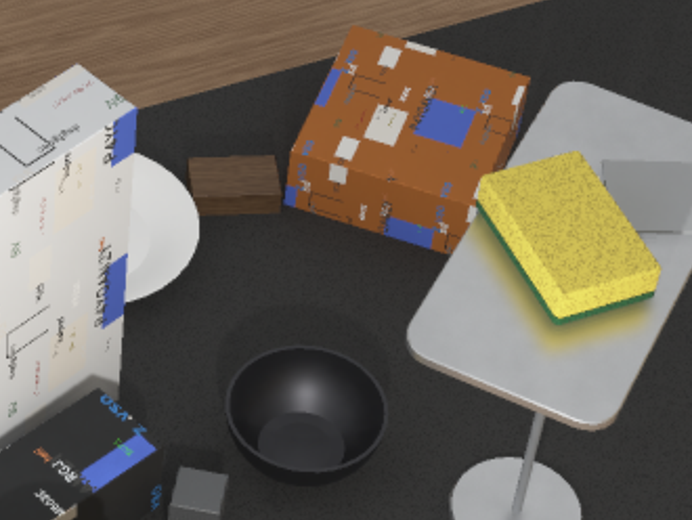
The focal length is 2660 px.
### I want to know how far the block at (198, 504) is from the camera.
Roughly 6.1 feet.

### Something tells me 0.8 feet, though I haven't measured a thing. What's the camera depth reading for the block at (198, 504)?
Roughly 6.1 feet.

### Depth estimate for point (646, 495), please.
Roughly 6.4 feet.

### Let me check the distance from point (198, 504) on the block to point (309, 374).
Roughly 0.5 feet.

